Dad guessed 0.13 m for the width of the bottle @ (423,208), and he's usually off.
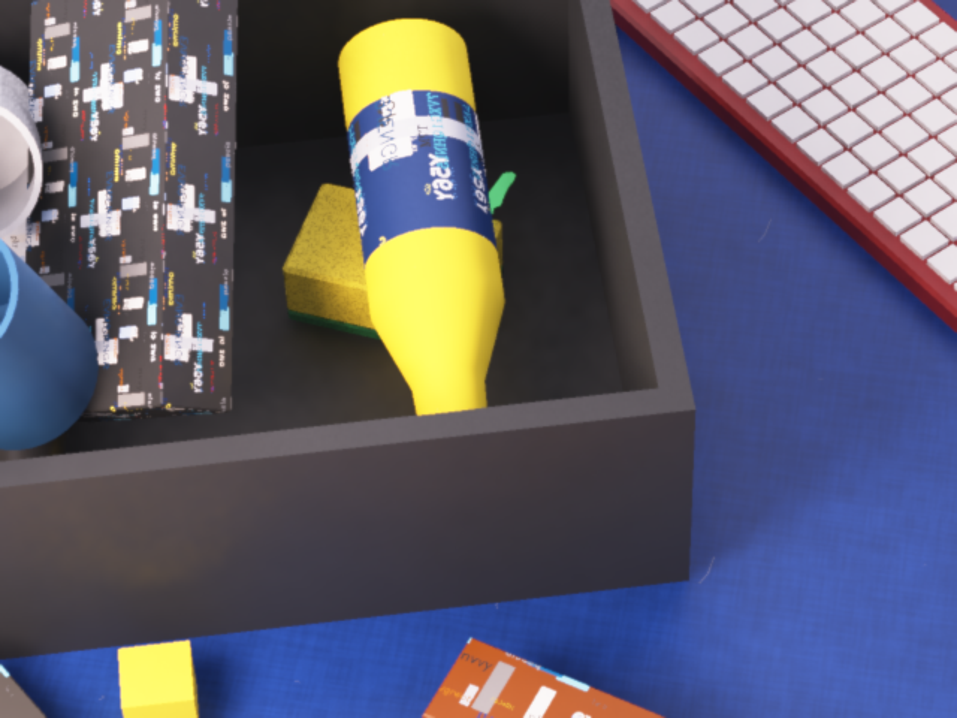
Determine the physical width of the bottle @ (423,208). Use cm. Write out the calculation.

Depth ≈ 141.1 cm
Edges: (360, 224), (489, 207)
Apparent size = √((489 − 360)² + (224 − 207)²) = 130 px
Focal length ≈ 3160 px
True size = depth × apparent size ÷ focal length = 141.1 × 130 ÷ 3160 = 5.8 cm
